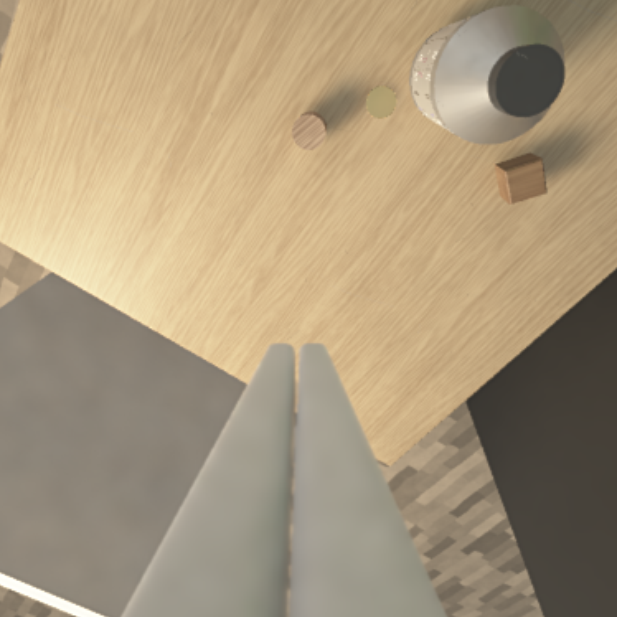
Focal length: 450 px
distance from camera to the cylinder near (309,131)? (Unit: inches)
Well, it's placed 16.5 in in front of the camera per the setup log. 16.5 in.
